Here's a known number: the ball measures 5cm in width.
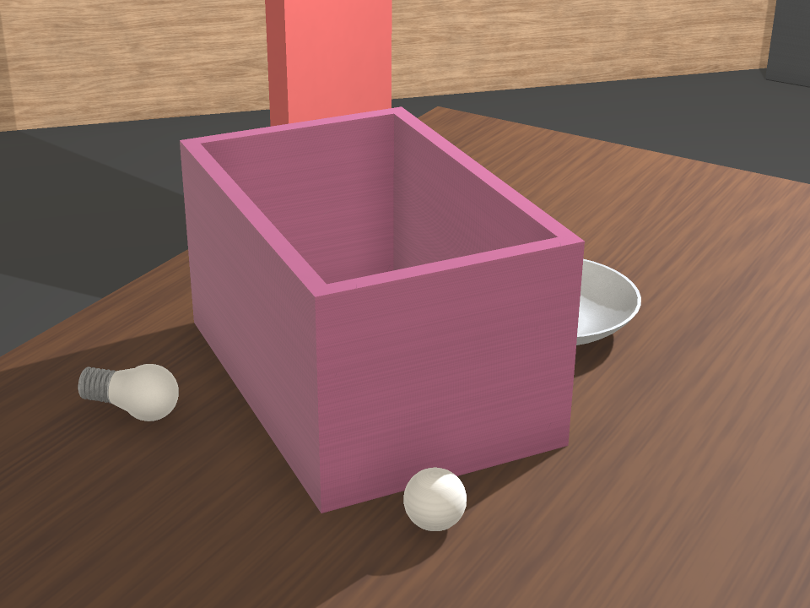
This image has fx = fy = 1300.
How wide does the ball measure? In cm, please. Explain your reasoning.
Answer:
True size ≈ 5.0 cm, as given
No estimate is needed, so the answer is 5.0 cm.
